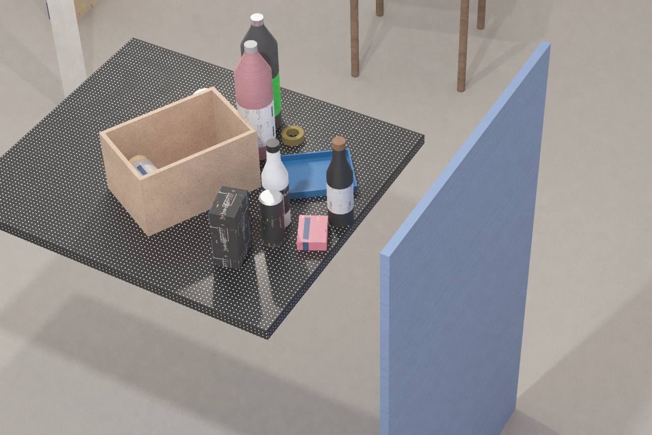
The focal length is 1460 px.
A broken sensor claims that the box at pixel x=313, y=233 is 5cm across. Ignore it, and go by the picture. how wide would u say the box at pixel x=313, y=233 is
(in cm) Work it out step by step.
Distance from the camera ≈ 326.8 cm
Endpoints: (297, 232), (327, 233)
Size in the image = sqrt((327 - 297)^2 + (233 - 232)^2) = 30 px
Physical size = distance from the camera * size in the image / focal length = 326.8 * 30 / 1460 = 6.7 cm
